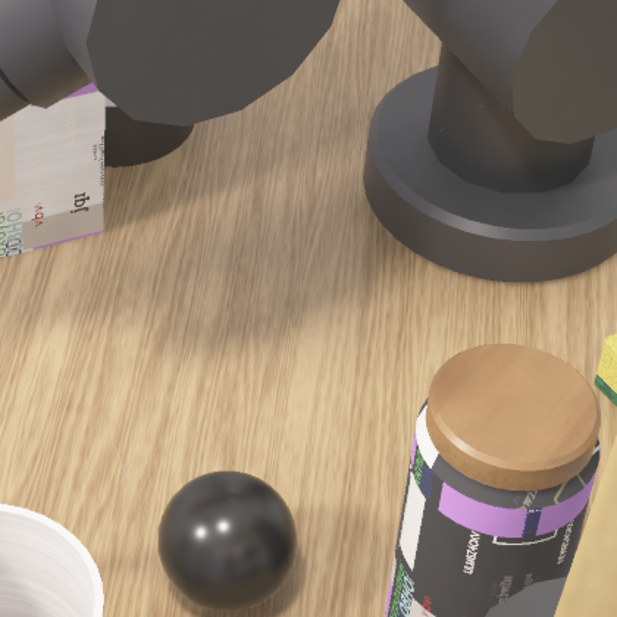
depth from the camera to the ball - 809 mm
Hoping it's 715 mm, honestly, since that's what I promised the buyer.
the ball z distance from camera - 809 mm
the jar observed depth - 736 mm
